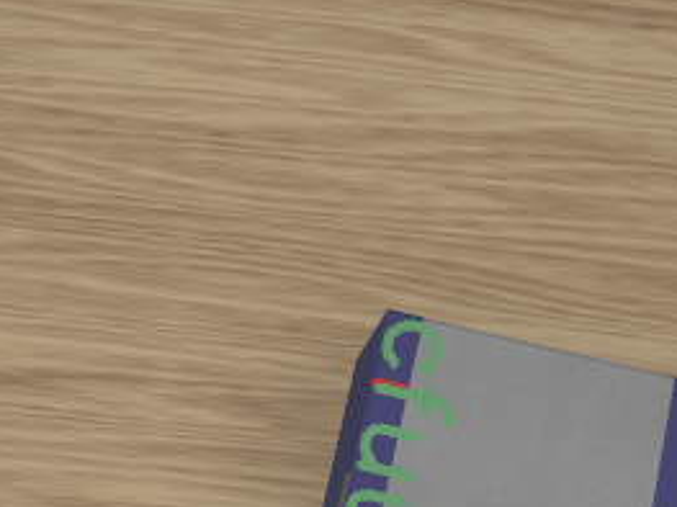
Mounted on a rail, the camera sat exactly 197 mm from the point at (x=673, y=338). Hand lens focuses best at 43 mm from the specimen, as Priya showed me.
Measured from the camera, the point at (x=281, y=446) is 183 mm away.
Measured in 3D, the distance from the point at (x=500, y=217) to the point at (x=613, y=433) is 71 mm.
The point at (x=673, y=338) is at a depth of 197 mm.
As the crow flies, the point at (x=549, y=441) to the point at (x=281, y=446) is 64 mm.
